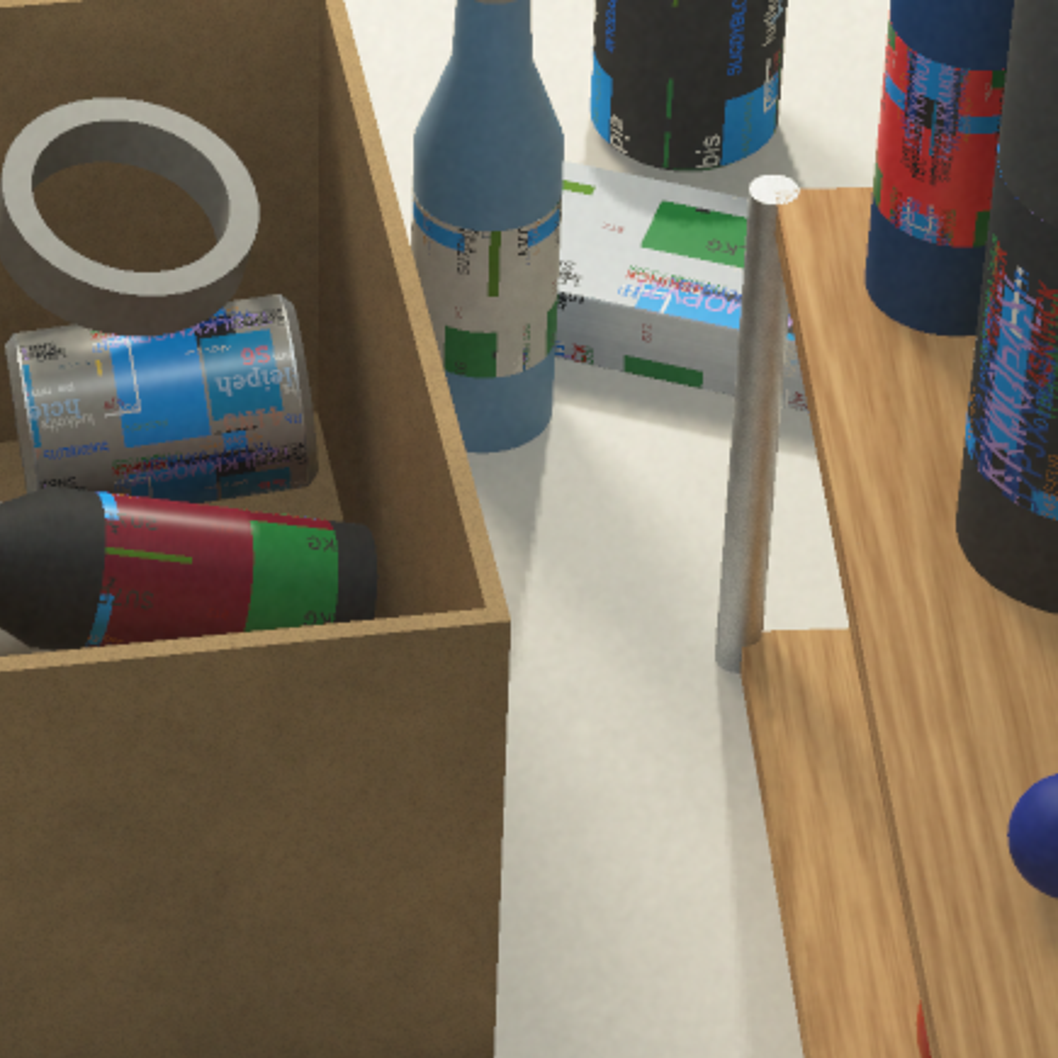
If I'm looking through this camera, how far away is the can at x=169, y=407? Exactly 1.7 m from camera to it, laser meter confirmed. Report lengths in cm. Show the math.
Distance from the camera ≈ 170.0 cm (your figure)
So the depth is 170.0 cm.
